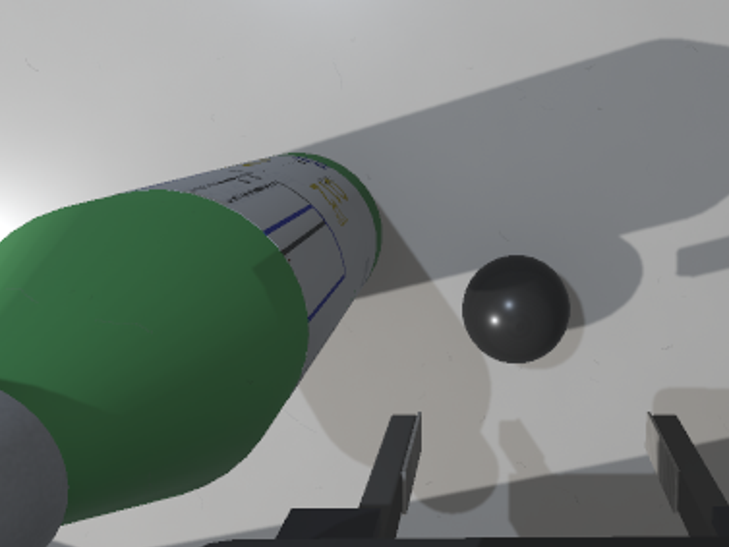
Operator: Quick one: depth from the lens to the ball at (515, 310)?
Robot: about 21.7 cm
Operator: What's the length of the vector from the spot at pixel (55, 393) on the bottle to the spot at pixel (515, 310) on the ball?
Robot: about 14.5 cm
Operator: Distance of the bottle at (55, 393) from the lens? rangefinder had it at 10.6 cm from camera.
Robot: 10.6 cm
